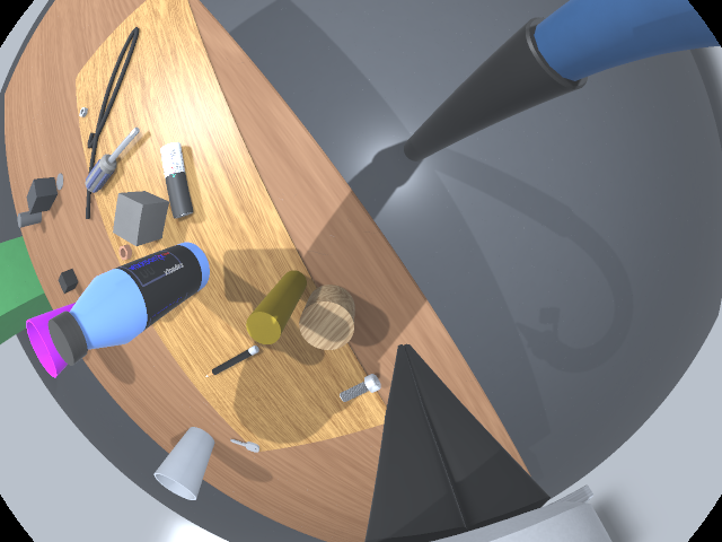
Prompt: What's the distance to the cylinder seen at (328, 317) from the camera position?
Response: roughly 0.2 metres

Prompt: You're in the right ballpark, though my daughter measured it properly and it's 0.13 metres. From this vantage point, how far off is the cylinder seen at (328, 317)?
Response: 0.13 metres

